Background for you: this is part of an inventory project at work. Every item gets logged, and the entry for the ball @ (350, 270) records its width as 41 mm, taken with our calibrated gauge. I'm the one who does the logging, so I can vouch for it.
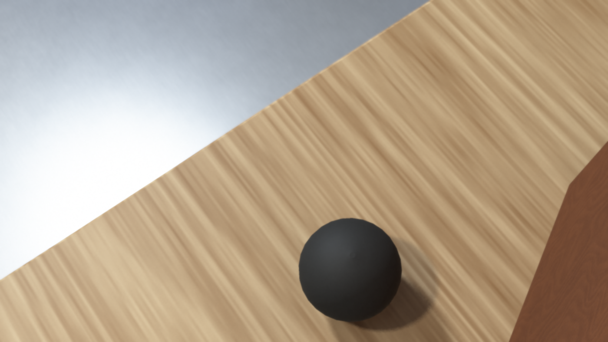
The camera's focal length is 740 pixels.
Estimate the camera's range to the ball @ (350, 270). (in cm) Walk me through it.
Real size = 4.1 cm, as given
Opposite edges: (313, 233), (386, 306)
Apparent size = √((386 − 313)² + (306 − 233)²) = 103 px
Depth = focal length × real size / apparent size = 740 × 4.1 / 103 = 29.5 cm
